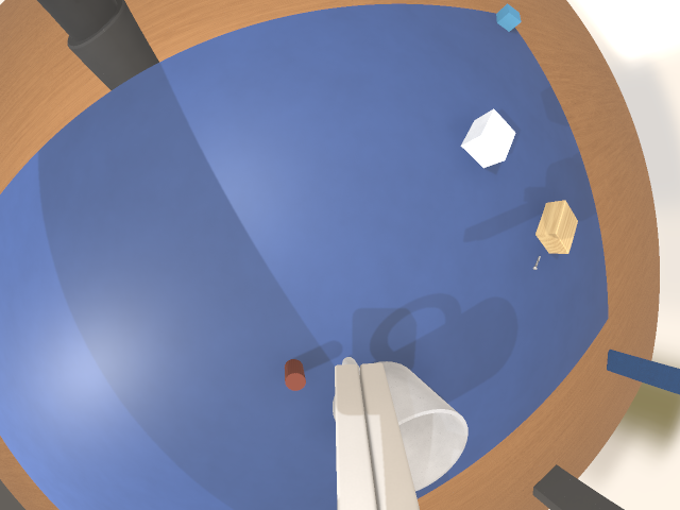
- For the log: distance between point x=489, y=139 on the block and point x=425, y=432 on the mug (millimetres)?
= 284
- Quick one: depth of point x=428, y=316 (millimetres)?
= 242
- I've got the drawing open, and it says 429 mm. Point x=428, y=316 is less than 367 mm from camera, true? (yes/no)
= No
